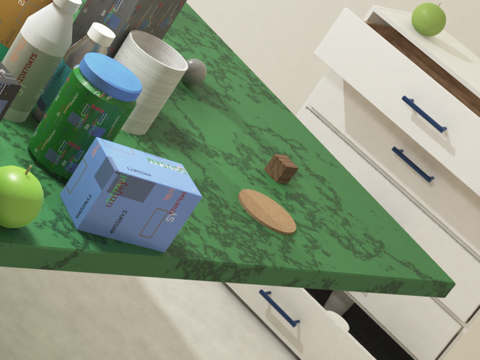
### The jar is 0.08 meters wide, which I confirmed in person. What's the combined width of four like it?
0.32 meters.

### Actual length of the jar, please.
0.15 meters.

